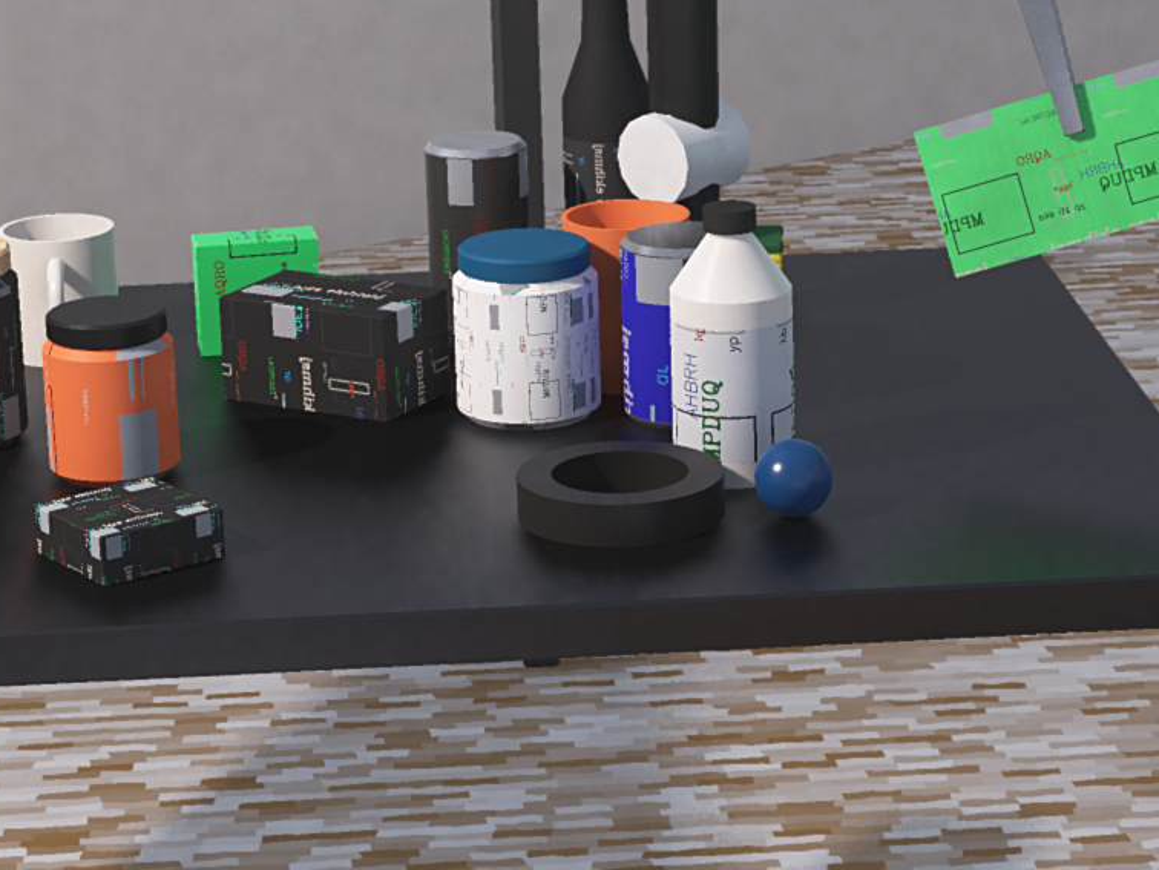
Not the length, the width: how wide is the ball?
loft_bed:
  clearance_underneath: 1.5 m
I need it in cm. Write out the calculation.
Depth ≈ 205.7 cm
Opposite edges: (755, 477), (831, 477)
Span in pixels = 831 - 755 = 76 px
Focal length ≈ 3800 px
Actual span = depth × span in pixels / focal length = 205.7 × 76 / 3800 = 4.1 cm
